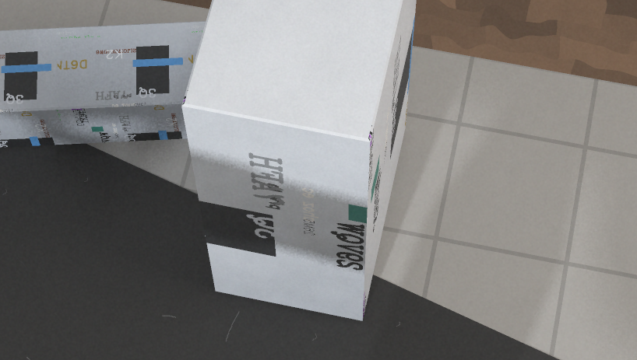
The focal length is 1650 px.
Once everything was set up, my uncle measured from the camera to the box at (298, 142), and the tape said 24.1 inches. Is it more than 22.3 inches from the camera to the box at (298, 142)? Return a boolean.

True

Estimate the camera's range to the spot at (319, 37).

Around 24.3 inches.

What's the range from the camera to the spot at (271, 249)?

Around 28.1 inches.

